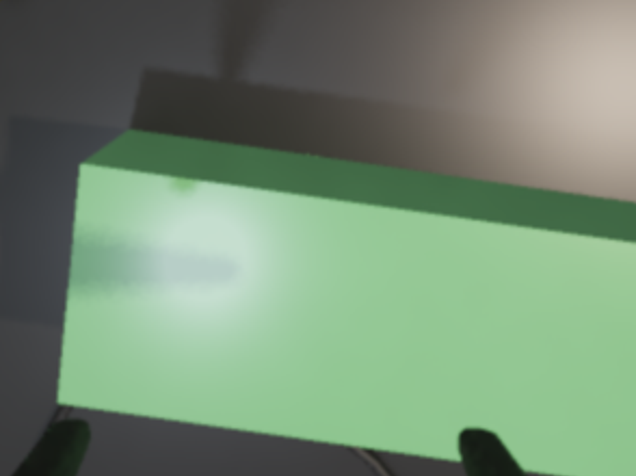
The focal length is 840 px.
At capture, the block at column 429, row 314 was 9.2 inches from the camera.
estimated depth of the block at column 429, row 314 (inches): 9.2
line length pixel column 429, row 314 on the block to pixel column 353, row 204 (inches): 1.5
